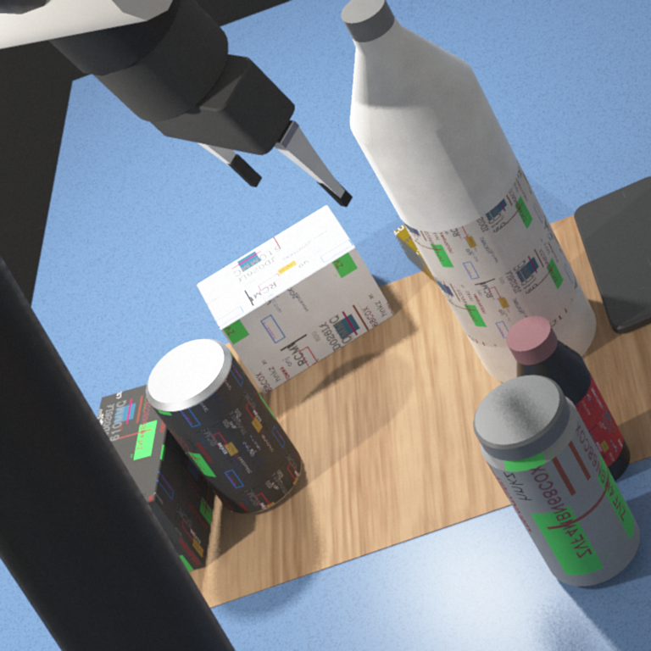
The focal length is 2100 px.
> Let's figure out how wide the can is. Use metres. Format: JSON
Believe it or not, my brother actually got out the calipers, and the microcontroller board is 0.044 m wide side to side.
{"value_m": 0.07}
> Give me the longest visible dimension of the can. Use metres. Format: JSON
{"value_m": 0.13}
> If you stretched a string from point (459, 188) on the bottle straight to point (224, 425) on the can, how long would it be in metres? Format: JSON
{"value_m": 0.24}
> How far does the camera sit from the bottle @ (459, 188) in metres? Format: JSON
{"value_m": 1.36}
